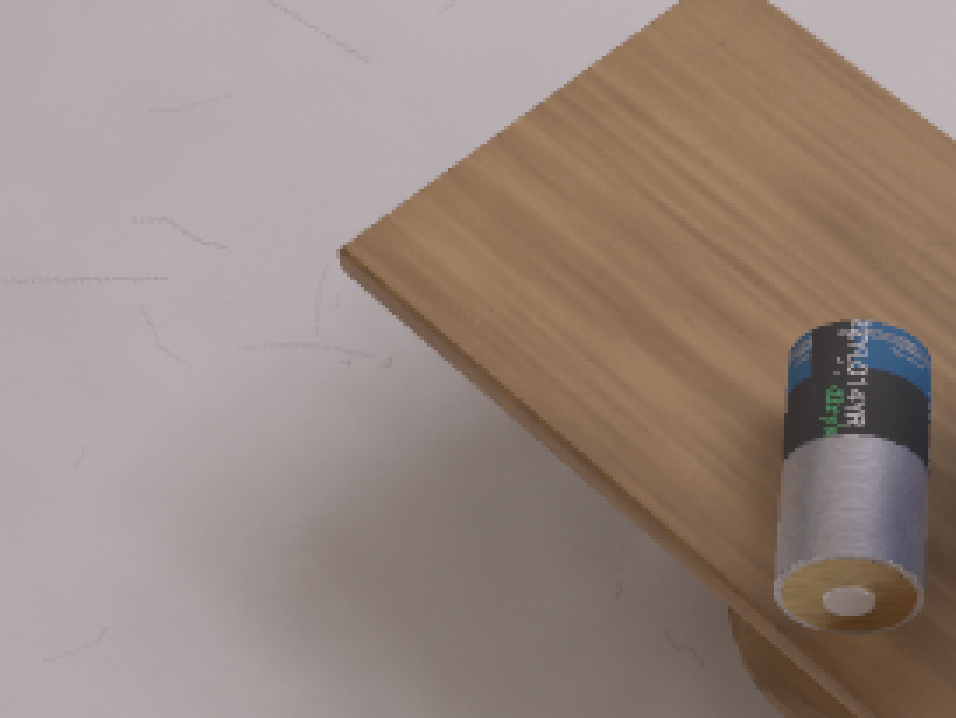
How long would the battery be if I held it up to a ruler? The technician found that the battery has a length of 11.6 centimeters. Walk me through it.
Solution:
Real size = 11.6 cm (given)
There's nothing to calculate: the length is 11.6 cm.
